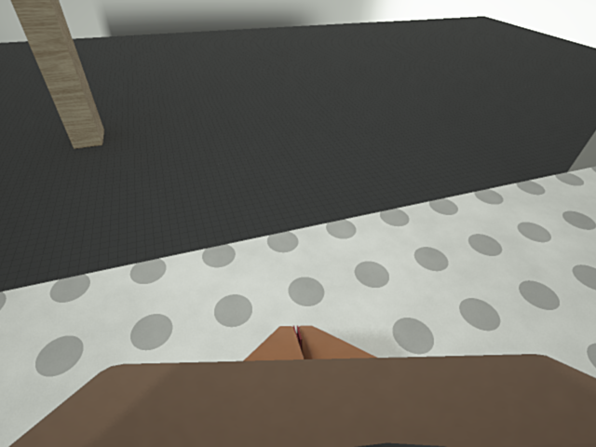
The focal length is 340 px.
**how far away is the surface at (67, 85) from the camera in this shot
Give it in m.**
~1.675 metres

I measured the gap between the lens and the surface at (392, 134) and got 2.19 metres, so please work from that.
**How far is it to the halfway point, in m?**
1.095 metres

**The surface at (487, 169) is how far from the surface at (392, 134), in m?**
~0.578 metres

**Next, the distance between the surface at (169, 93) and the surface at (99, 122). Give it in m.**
~0.72 metres

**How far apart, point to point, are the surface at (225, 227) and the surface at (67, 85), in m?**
~1.136 metres

